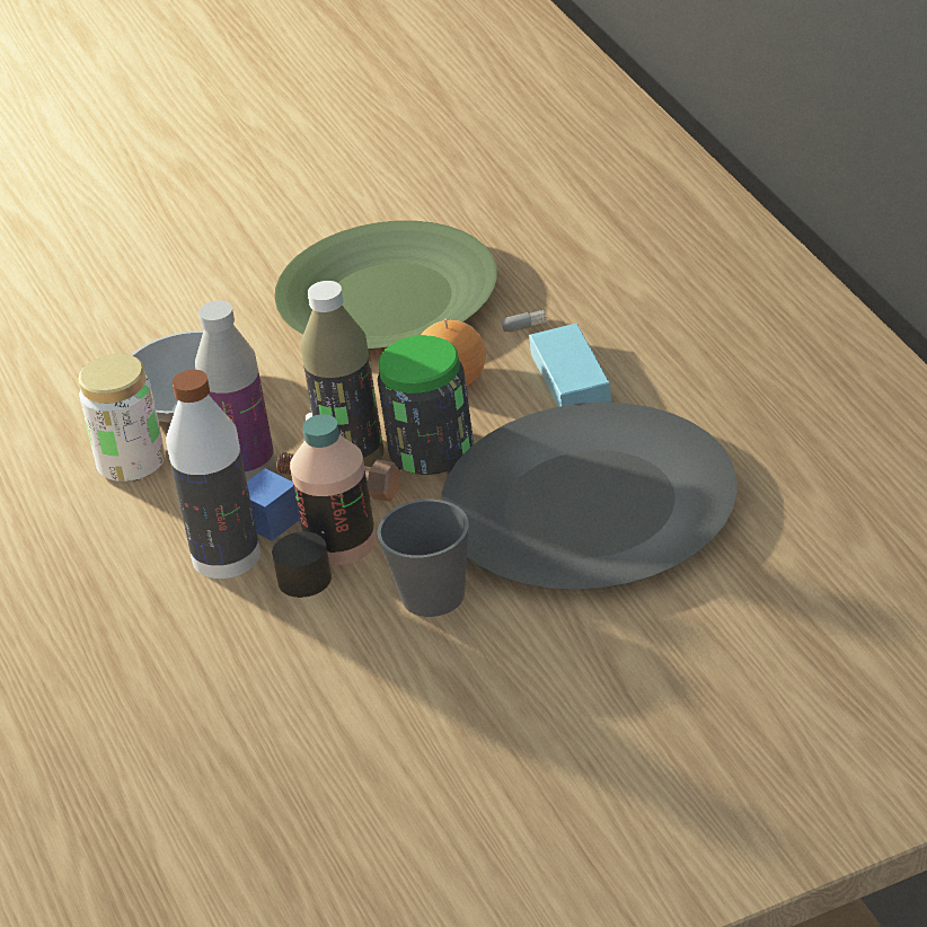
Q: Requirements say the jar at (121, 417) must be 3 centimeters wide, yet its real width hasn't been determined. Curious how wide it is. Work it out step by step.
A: Distance from the camera ≈ 259.8 cm
Edges: (87, 425), (154, 409)
Size in the image = sqrt((154 - 87)^2 + (425 - 409)^2) = 69 px
Focal length ≈ 2870 px
Actual size = distance from the camera * size in the image / focal length = 259.8 * 69 / 2870 = 6.2 cm
